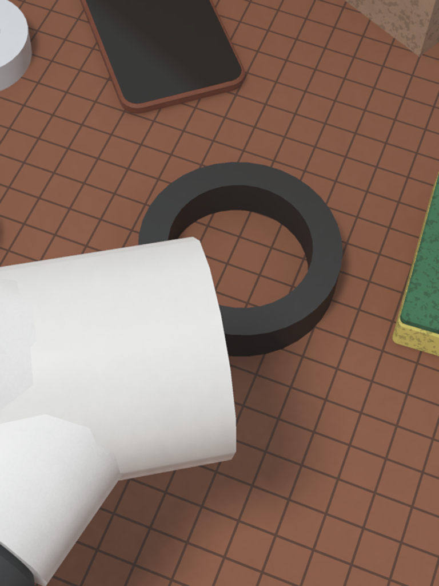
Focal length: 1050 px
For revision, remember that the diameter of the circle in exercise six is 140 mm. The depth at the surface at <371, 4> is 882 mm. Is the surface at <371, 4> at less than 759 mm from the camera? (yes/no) No
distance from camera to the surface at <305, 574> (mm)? 657
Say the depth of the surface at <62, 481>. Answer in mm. 453
